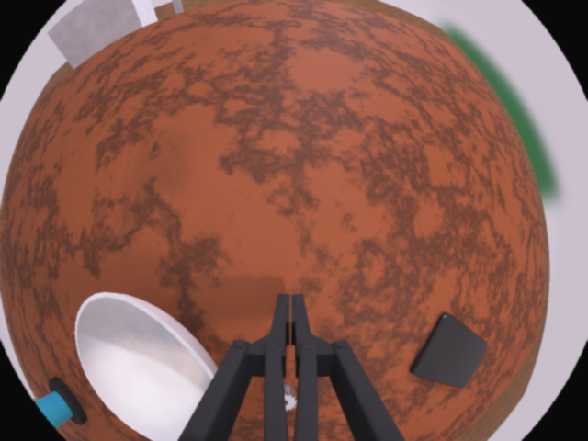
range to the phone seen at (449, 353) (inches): 5.2
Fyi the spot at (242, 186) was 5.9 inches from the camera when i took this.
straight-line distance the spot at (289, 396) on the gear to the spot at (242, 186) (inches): 6.7
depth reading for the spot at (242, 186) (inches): 5.9
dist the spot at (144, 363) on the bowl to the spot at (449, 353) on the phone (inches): 12.1
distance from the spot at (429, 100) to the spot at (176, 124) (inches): 13
